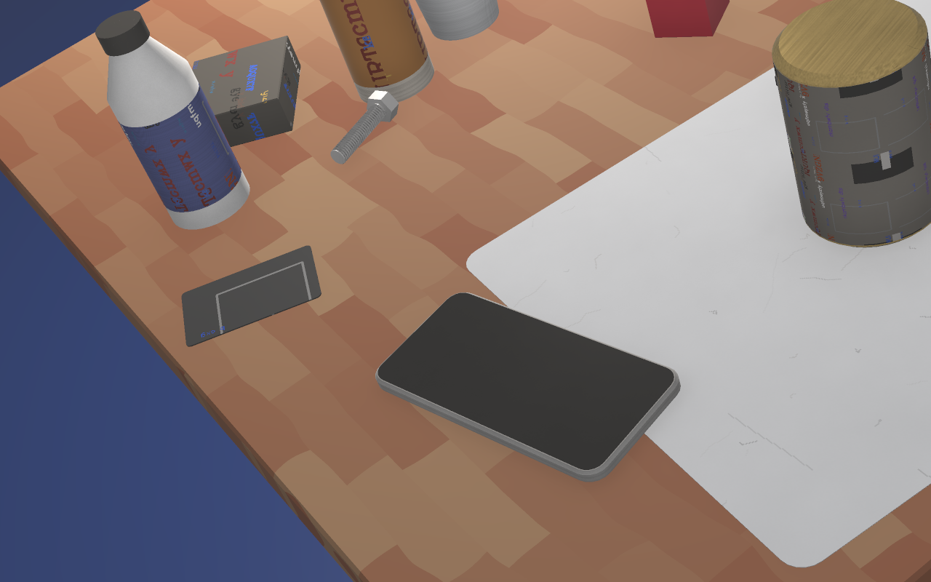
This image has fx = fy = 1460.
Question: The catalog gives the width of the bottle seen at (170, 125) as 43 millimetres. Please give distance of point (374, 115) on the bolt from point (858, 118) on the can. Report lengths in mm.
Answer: 291 millimetres

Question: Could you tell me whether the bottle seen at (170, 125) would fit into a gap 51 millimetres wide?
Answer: yes

